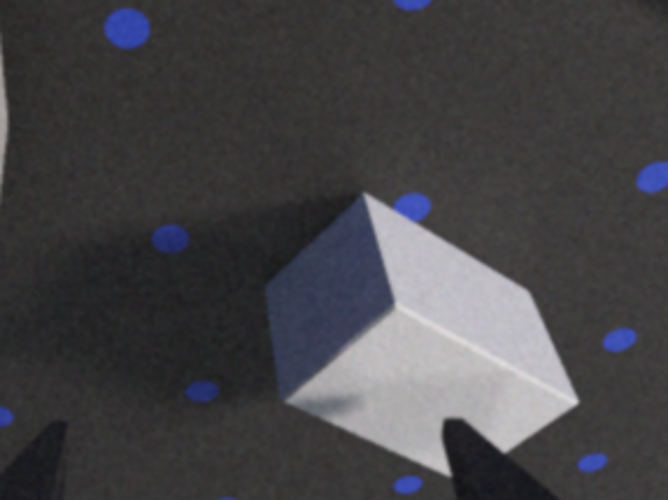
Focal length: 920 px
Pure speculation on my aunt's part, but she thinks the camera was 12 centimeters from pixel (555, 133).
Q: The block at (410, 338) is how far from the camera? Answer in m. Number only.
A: 0.168
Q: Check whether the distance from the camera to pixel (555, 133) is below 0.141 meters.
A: no
